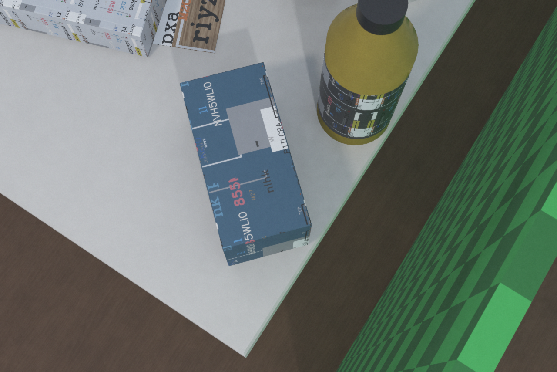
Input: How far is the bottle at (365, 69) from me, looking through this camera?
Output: Around 46 cm.
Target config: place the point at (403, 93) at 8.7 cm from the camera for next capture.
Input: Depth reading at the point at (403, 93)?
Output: The depth is 59.4 cm.
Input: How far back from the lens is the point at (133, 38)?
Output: The depth is 57.2 cm.
